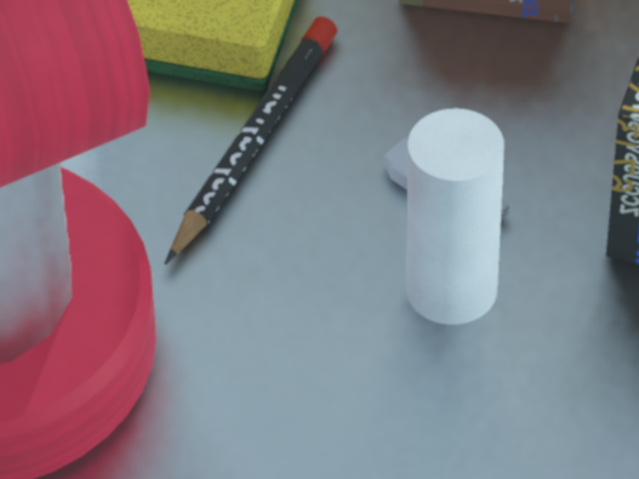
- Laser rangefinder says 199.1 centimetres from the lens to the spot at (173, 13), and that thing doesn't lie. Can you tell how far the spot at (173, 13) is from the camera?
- 199.1 centimetres.
